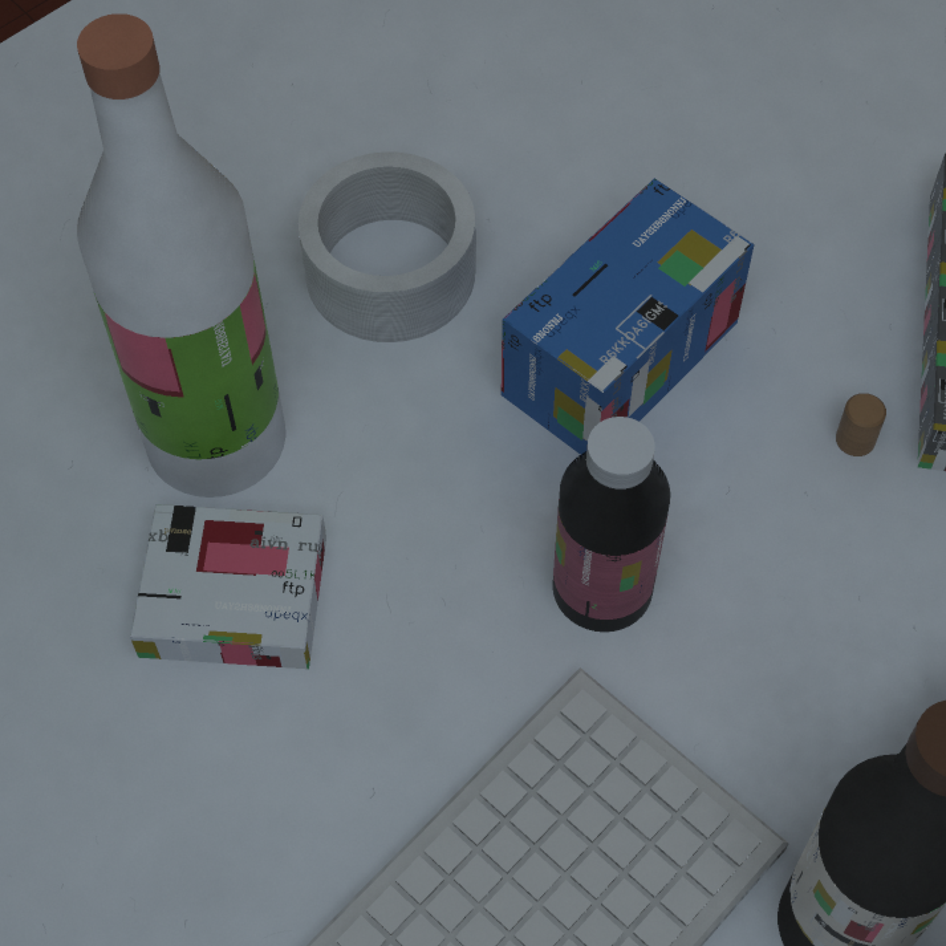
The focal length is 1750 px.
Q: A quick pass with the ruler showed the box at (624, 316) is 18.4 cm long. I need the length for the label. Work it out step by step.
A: Real size: about 18.4 cm (as stated)
Answer: 18.4 cm
